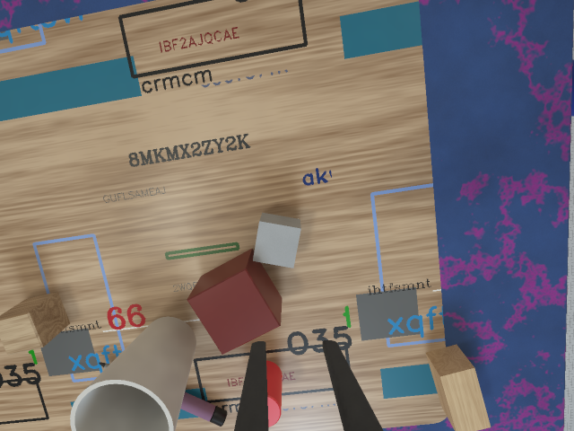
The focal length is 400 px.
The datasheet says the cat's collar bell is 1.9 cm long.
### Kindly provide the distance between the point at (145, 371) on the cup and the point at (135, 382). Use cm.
Approx. 1.5 cm.

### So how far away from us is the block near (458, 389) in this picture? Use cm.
Approx. 31.9 cm.

